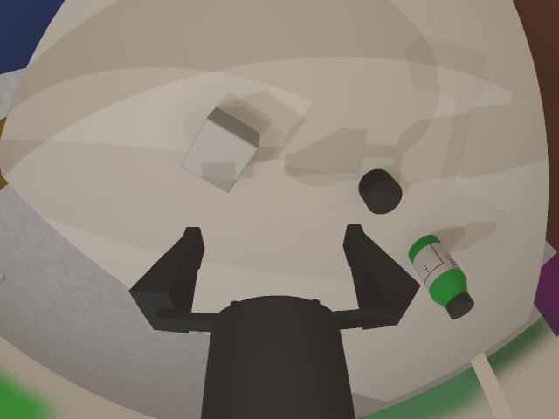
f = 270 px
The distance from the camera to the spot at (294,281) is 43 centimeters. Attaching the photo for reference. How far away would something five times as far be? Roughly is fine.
215 centimeters

